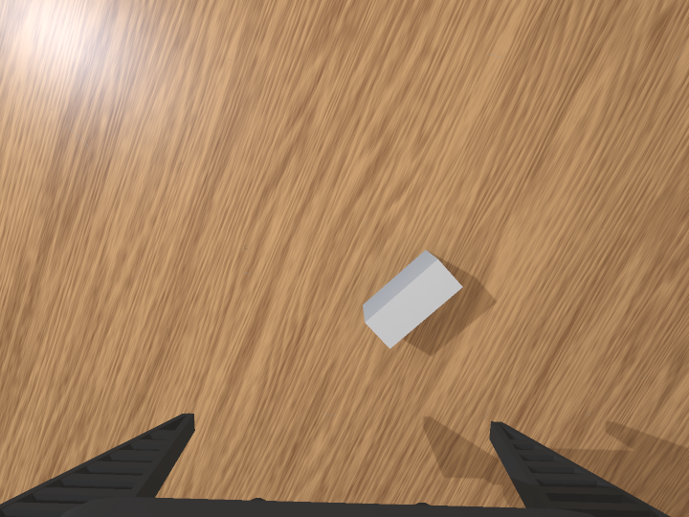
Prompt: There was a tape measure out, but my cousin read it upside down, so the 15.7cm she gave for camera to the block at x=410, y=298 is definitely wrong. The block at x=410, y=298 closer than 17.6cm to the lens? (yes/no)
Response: no

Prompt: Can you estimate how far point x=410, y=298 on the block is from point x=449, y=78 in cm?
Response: ~13cm

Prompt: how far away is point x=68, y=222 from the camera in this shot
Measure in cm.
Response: ~24.1cm

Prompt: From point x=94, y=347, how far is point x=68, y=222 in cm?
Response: ~8.3cm

